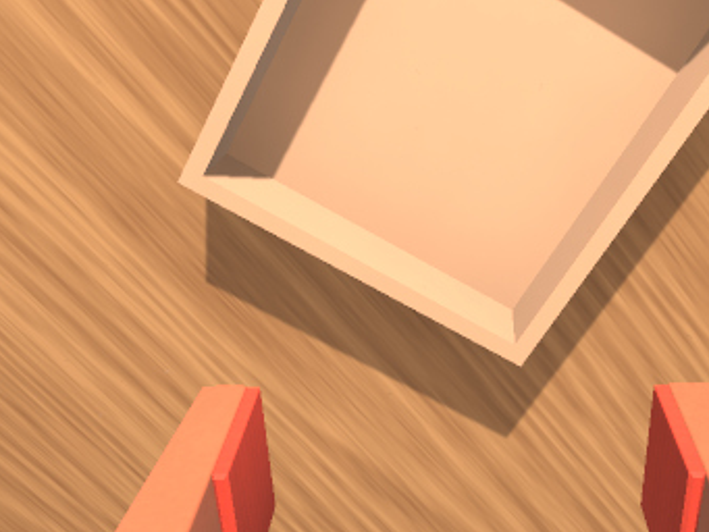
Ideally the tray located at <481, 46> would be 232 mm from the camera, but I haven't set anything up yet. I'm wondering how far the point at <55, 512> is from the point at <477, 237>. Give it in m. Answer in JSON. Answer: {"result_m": 0.259}
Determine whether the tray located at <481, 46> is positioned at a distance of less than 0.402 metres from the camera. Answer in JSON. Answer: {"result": true}
